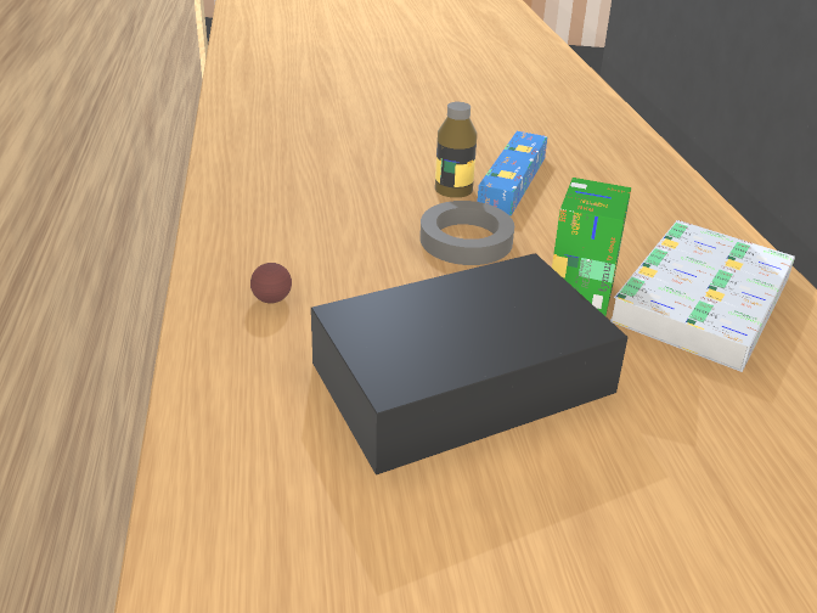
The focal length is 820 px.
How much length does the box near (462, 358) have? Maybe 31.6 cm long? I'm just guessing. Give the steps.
Distance ≈ 74.4 cm
Edge pixels: (331, 395), (592, 305)
Apparent size = √((592 - 331)² + (395 - 305)²) = 276 px
Physical size = distance × apparent size / focal length = 74.4 × 276 / 820 = 25.0 cm
